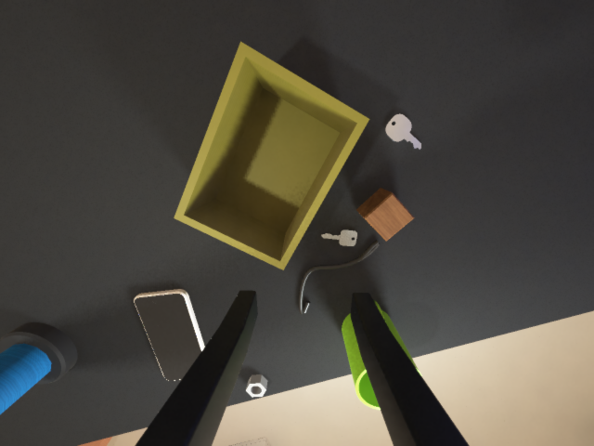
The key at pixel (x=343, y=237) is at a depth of 26.1 cm.
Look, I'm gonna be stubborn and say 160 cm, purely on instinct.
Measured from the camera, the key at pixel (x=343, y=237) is 26.1 cm away.
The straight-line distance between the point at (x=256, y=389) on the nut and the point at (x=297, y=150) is 33.8 cm.
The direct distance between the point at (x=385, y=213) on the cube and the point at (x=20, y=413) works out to 63.1 cm.
